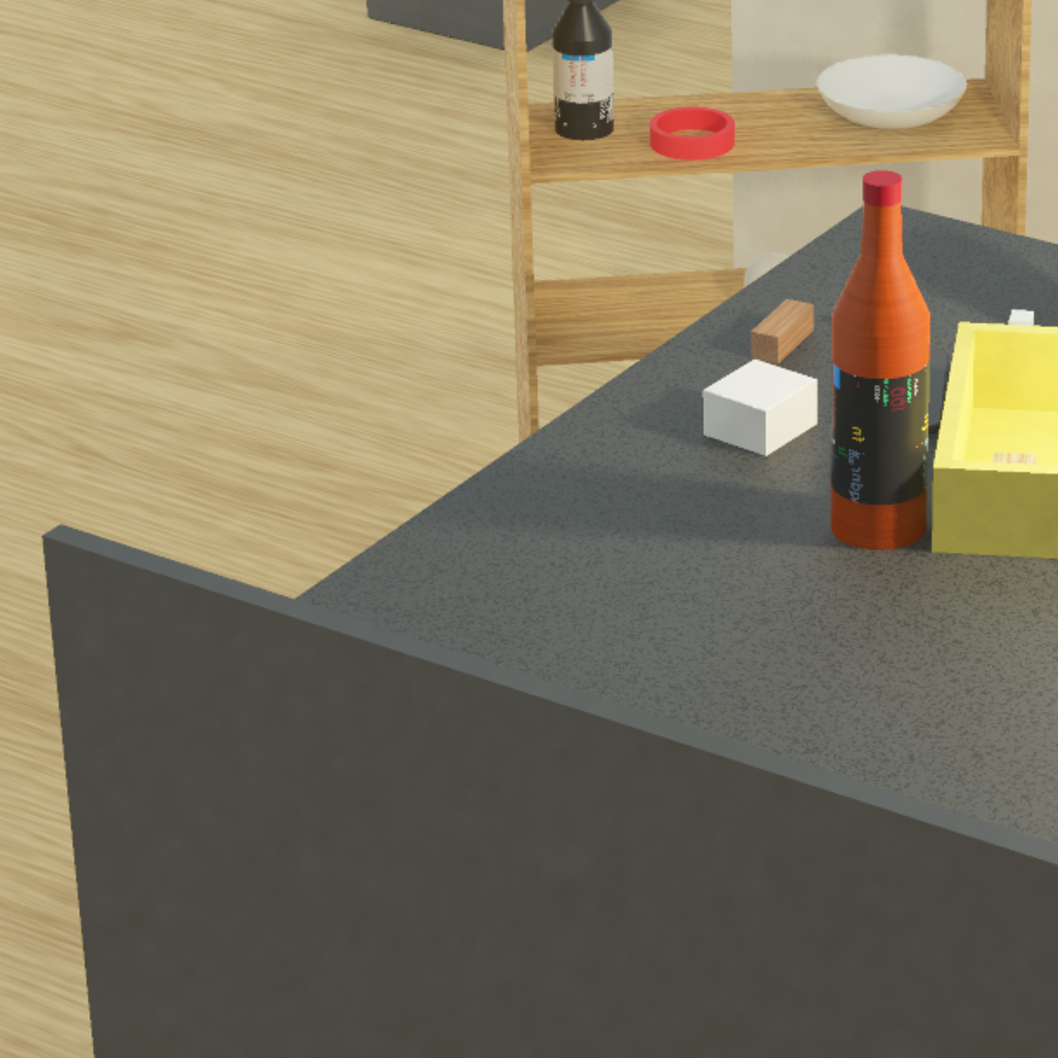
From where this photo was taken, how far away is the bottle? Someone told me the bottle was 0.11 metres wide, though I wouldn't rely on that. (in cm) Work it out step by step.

True span ≈ 7.4 cm
Opposite edges: (832, 359), (929, 359)
Span in pixels = 929 - 832 = 97 px
Focal length ≈ 3970 px
Distance from the camera = focal length * true span / span in pixels = 3970 * 7.4 / 97 = 302.9 cm
